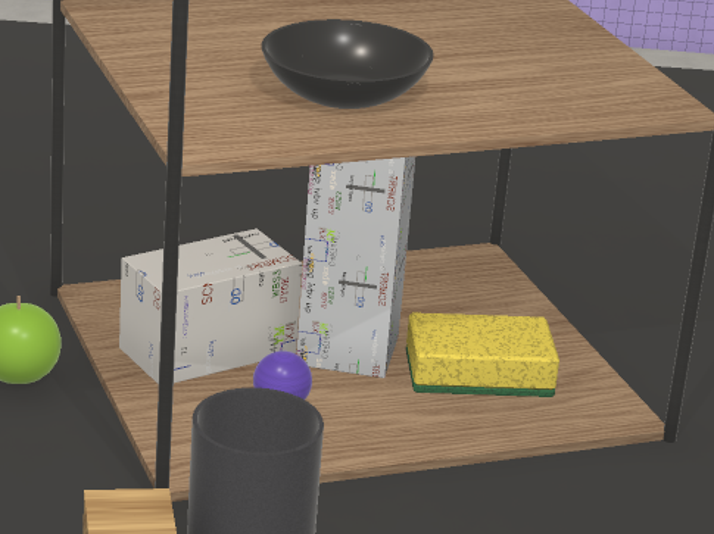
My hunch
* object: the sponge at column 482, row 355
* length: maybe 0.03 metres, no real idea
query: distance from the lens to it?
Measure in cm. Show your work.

Real size ≈ 11.1 cm
Opposite edges: (406, 352), (558, 357)
Apparent size = √((558 − 406)² + (357 − 352)²) = 152 px
Focal length ≈ 2140 px
Depth = focal length × real size / apparent size = 2140 × 11.1 / 152 = 156.3 cm
